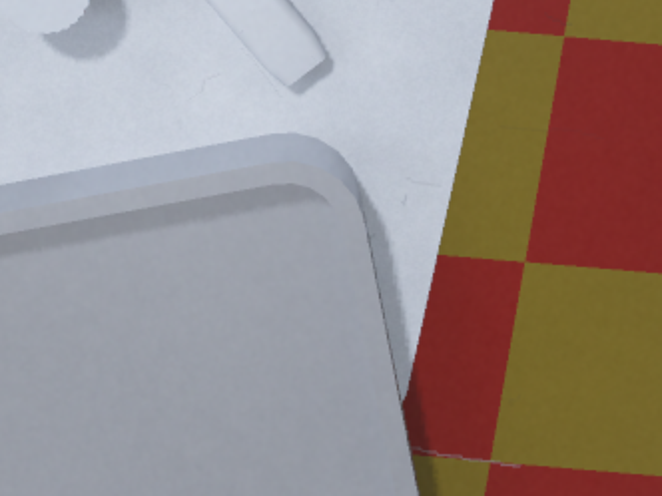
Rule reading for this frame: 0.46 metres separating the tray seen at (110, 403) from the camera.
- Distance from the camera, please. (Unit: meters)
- 0.46 metres.
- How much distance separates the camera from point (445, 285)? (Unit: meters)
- 0.451 metres.
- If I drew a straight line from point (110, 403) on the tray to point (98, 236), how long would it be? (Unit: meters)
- 0.057 metres.
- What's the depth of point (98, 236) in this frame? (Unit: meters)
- 0.436 metres.
